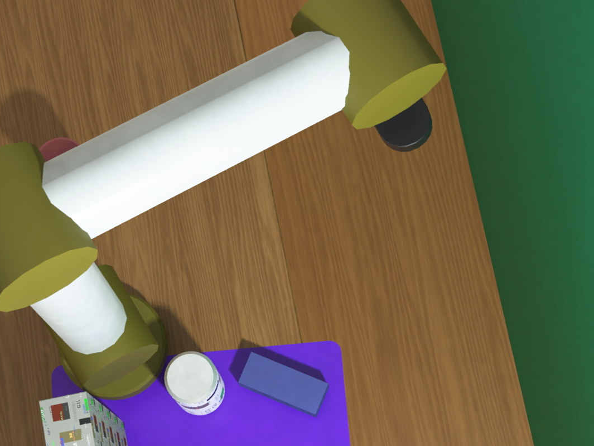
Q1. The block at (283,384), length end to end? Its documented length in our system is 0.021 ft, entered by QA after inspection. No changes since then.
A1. It looks closer to 0.4 ft, so I'd double-check that 0.021 ft.

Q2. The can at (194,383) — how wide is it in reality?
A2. Roughly 0.2 ft

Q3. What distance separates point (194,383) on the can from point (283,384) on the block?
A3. Roughly 0.4 ft

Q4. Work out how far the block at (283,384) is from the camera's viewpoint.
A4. Roughly 6.5 ft

